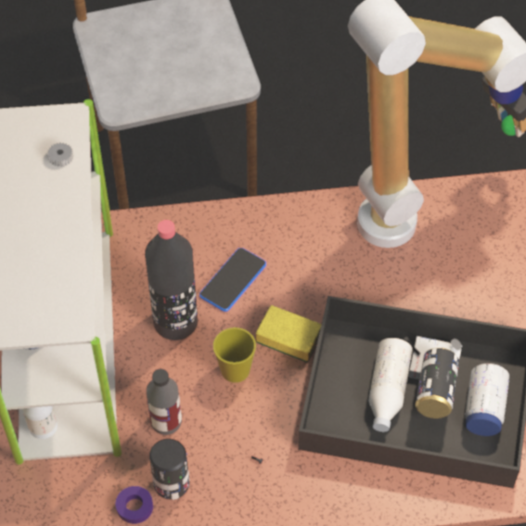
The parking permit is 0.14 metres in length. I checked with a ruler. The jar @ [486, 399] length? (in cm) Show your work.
Depth ≈ 252.6 cm
Endpoints: (482, 434), (492, 363)
Size in pixels = sqrt((492 - 482)^2 + (434 - 363)^2) = 72 px
Focal length ≈ 1360 px
Actual size = depth * size in pixels / focal length = 252.6 * 72 / 1360 = 13.4 cm
